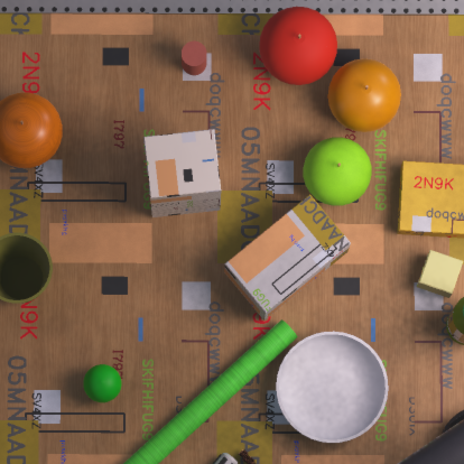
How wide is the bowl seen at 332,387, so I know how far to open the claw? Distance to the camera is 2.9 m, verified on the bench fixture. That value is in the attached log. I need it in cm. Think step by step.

Distance ≈ 290.0 cm (your figure)
Opposite edges: (277, 387), (387, 387)
Size in pixels = 387 - 277 = 110 px
Focal length ≈ 2790 px
Physical size = distance × size in pixels / focal length = 290.0 × 110 / 2790 = 11.4 cm
